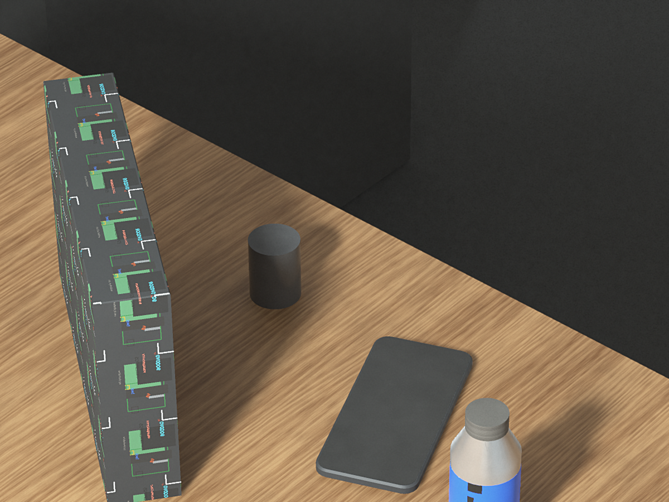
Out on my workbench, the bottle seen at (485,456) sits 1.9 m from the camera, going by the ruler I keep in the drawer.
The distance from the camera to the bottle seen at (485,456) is 1.9 m.
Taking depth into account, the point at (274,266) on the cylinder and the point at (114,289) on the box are 0.27 m apart.
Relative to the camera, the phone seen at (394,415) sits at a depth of 2.05 m.
